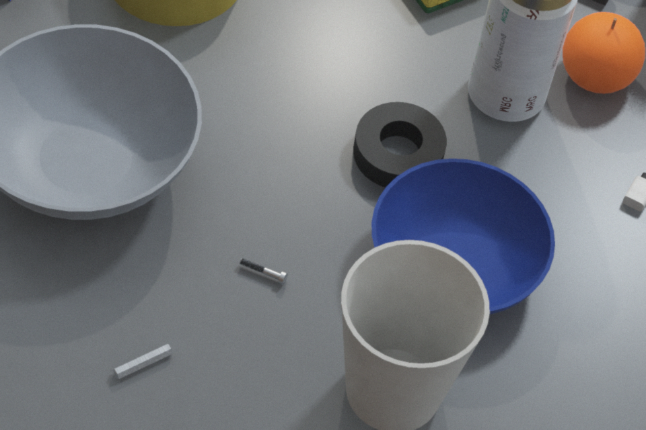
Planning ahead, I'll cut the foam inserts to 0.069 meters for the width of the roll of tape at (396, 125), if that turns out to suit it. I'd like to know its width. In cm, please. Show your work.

Distance from the camera ≈ 118.1 cm
Endpoints: (354, 159), (436, 119)
Span in pixels = sqrt((436 - 354)^2 + (159 - 119)^2) = 91 px
Focal length ≈ 1600 px
Real span = distance from the camera * span in pixels / focal length = 118.1 * 91 / 1600 = 6.7 cm
